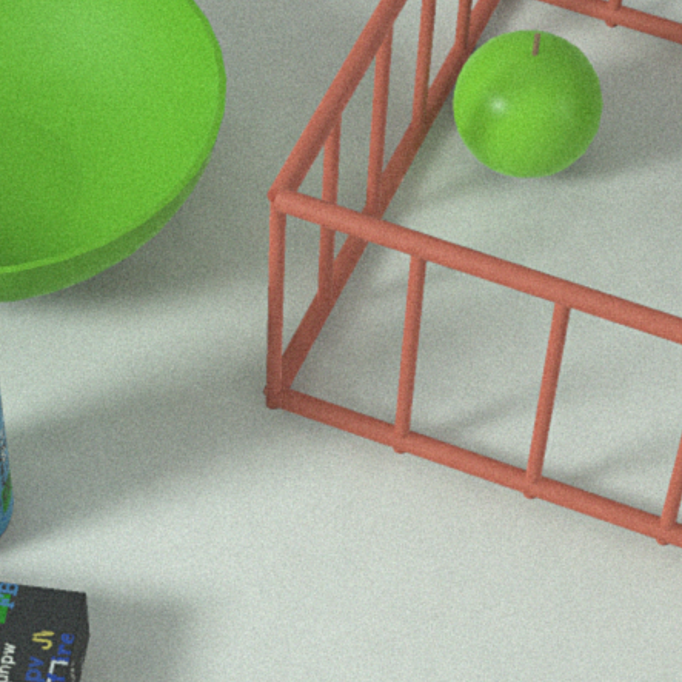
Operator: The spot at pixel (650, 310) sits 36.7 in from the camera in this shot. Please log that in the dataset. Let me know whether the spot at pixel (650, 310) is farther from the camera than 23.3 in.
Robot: Yep
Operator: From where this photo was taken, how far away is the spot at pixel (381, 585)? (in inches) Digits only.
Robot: 39.8
